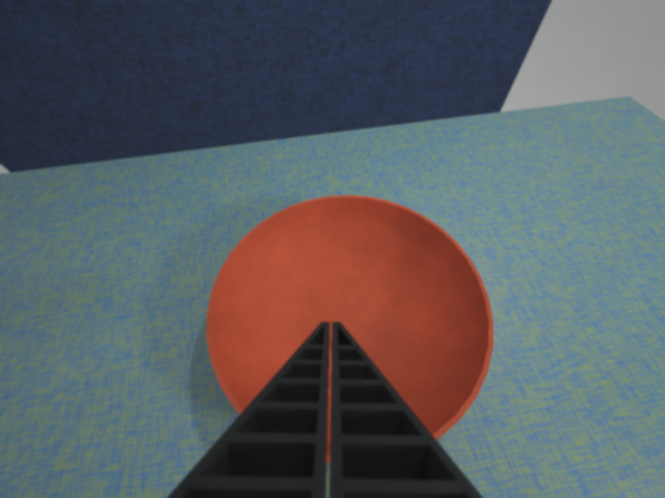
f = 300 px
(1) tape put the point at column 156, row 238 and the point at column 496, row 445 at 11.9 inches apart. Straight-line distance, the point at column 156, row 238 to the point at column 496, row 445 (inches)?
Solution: 11.9
